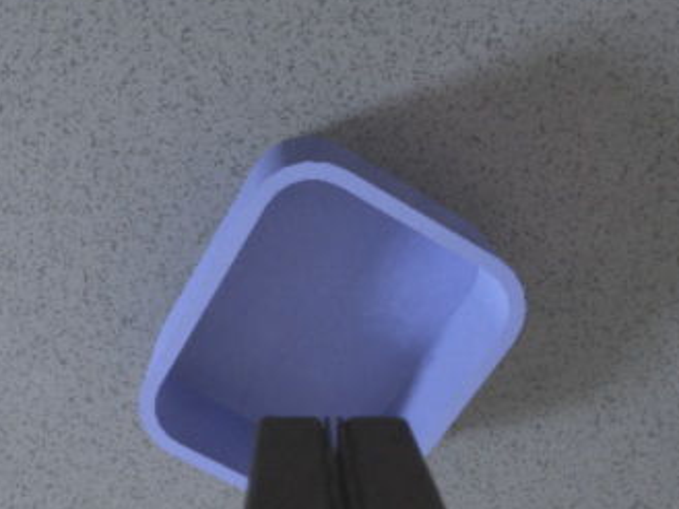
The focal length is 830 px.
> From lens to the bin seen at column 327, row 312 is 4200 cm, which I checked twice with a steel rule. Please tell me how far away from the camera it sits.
It looks closer to 35.9 cm, so I'd double-check that 4200 cm.
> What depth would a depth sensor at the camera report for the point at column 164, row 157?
33.7 cm.
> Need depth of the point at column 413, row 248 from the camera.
35.3 cm.
